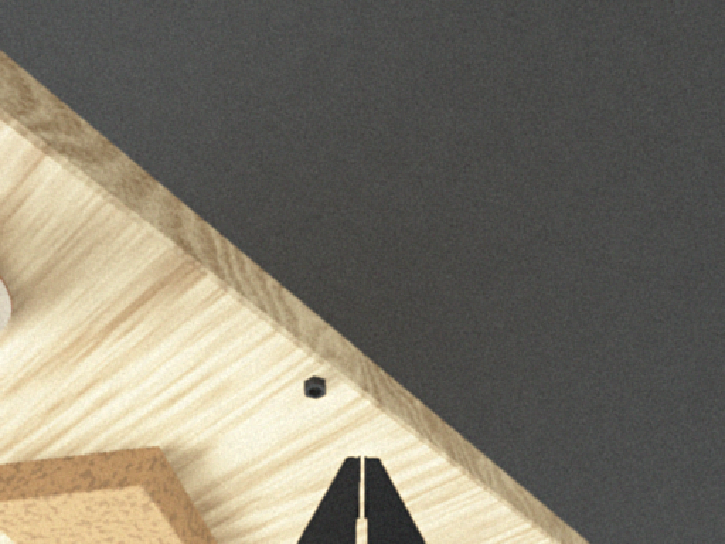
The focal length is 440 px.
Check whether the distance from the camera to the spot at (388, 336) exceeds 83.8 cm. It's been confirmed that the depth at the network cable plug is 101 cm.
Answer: yes
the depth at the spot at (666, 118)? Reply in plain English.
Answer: The camera is separated from the spot at (666, 118) by 83.5 cm.
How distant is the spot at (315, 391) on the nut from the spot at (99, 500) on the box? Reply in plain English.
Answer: Measured point to point, the spot at (99, 500) on the box and the spot at (315, 391) on the nut are 11.5 cm apart.
